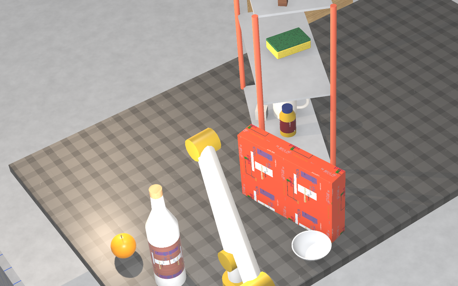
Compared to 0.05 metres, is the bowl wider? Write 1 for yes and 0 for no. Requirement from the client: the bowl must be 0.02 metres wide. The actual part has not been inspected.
1
